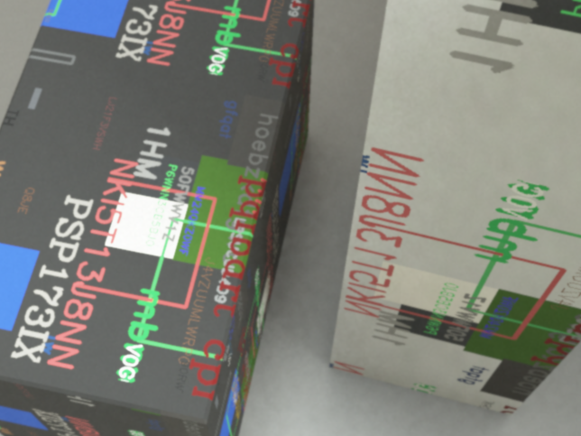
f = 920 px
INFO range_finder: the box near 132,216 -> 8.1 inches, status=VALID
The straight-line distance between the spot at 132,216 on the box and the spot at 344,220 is 4 inches.
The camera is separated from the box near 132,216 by 8.1 inches.
